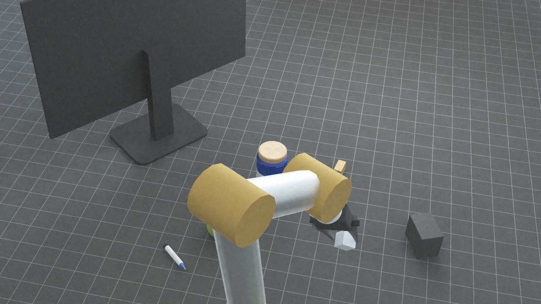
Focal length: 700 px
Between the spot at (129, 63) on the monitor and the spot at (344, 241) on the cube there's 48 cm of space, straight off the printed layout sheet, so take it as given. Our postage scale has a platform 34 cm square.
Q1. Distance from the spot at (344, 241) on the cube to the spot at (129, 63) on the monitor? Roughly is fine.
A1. That's given as 48 cm.

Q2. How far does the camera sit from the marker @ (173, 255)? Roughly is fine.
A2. Depth: 111 cm.

